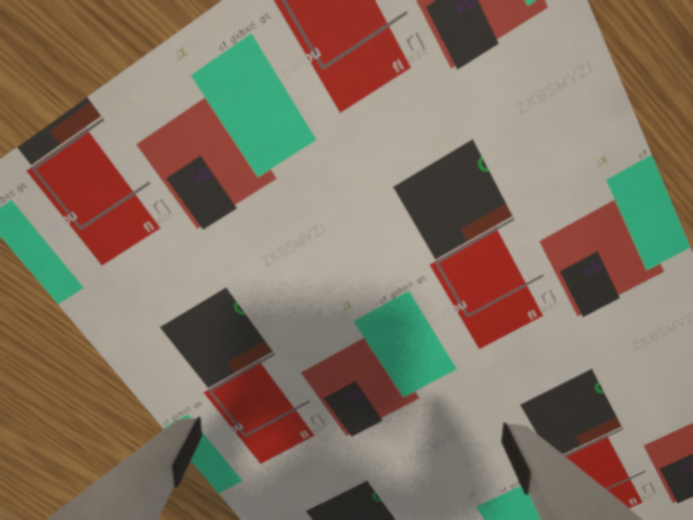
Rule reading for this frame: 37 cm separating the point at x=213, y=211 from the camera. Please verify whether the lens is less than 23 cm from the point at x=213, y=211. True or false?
false
